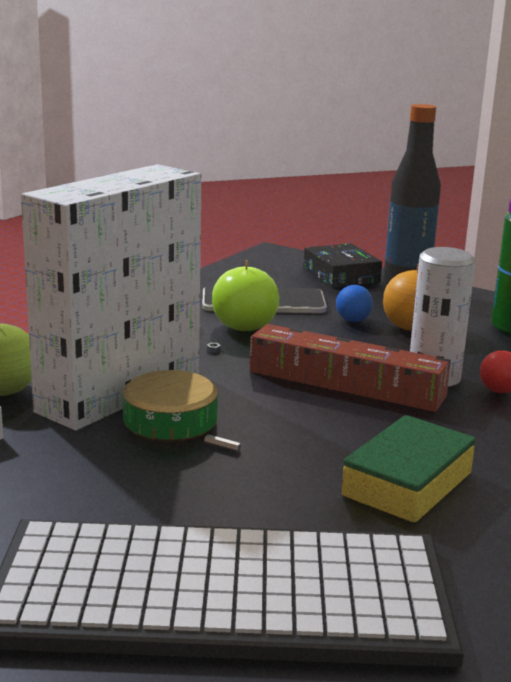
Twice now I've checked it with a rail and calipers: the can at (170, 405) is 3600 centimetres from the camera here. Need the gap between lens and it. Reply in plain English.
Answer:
That 3600 centimetres doesn't fit this picture. I'd estimate 85.7 centimetres.
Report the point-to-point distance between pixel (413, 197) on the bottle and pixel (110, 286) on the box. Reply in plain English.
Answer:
Just about 47.2 centimetres.
